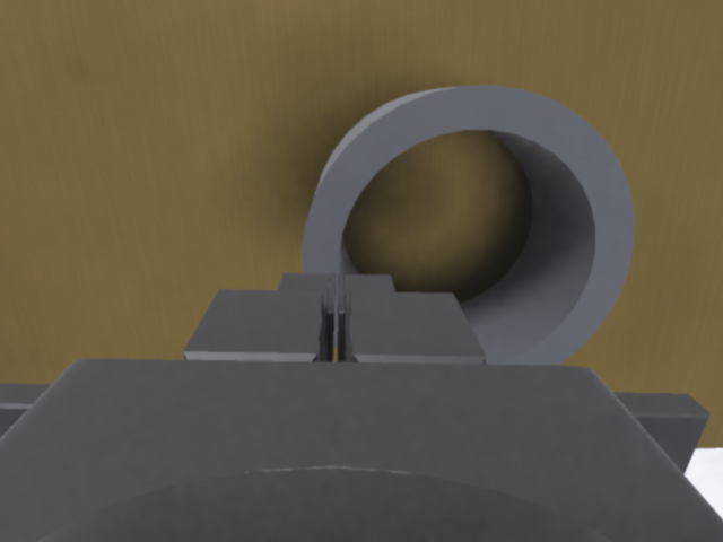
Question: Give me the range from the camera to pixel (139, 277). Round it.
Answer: 19 cm

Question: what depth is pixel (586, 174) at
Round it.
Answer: 13 cm

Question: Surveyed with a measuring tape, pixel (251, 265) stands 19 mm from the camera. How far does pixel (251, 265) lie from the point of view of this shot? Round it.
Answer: That 19 mm doesn't fit this picture. I'd estimate 19 cm.

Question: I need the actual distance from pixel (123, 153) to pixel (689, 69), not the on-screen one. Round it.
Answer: 21 cm

